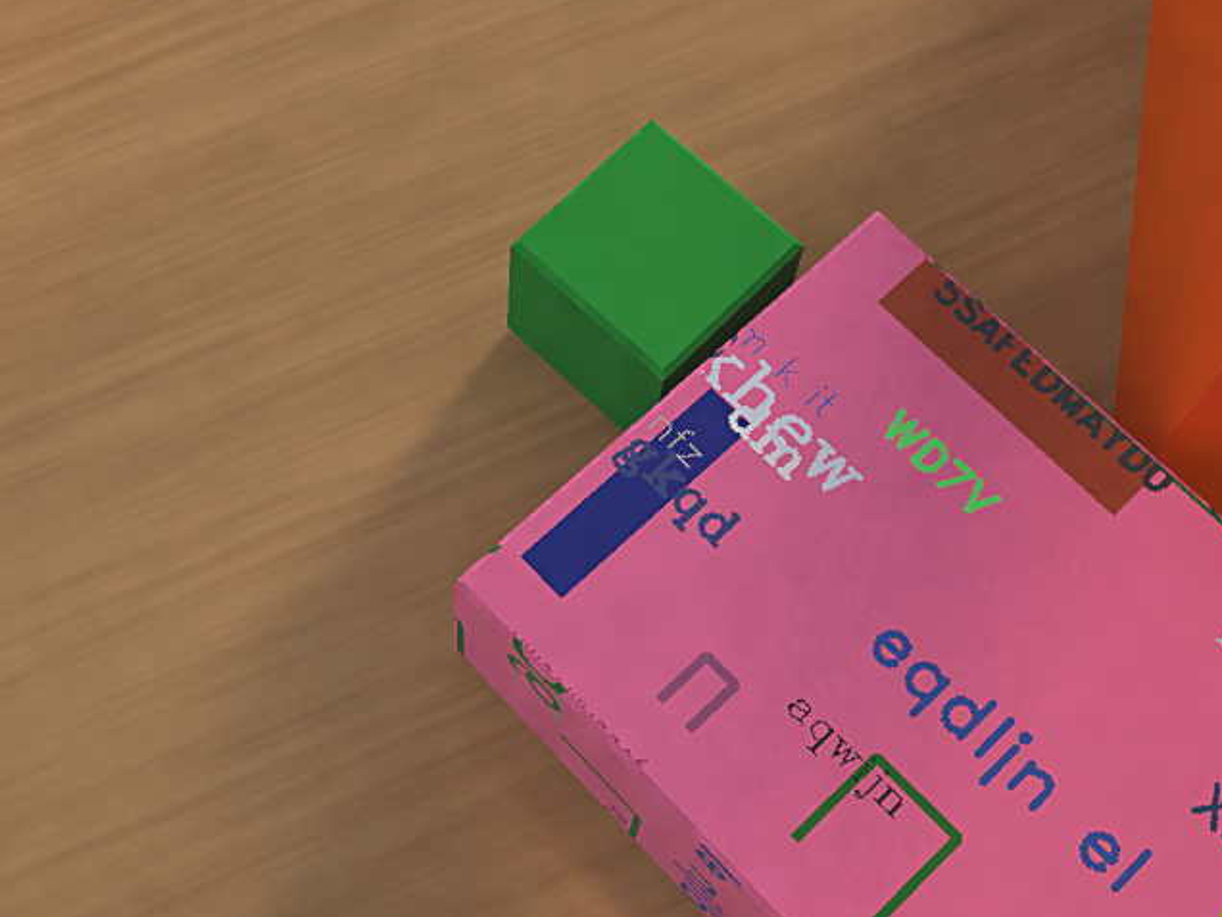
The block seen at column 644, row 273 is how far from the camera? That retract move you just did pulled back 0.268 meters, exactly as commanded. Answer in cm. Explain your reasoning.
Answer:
Actual size ≈ 3.4 cm
Edge pixels: (545, 361), (735, 190)
Size in the image = √((735 - 545)² + (361 - 190)²) = 256 px
Focal length ≈ 2120 px
Distance from the camera = focal length × actual size / size in the image = 2120 × 3.4 / 256 = 28.2 cm
